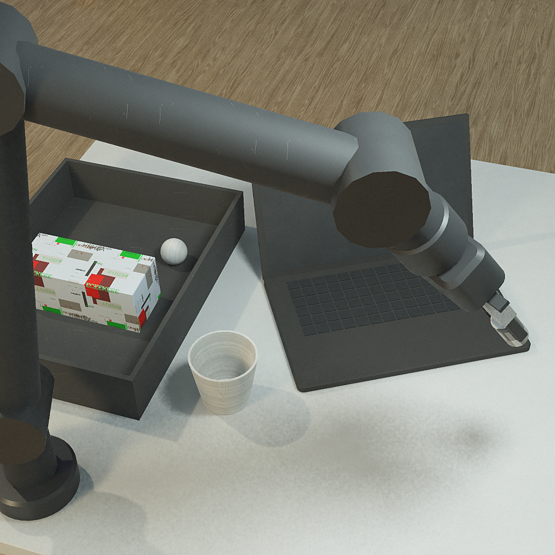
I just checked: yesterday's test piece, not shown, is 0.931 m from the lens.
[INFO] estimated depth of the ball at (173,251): 1.407 m.
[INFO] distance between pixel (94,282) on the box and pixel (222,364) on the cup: 0.212 m.
